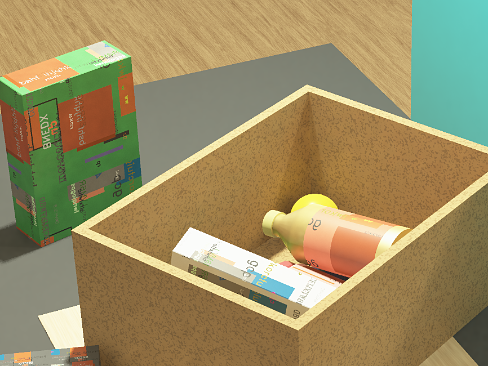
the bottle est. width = 7cm
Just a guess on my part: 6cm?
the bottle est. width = 7cm
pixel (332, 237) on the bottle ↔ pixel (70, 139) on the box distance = 38cm
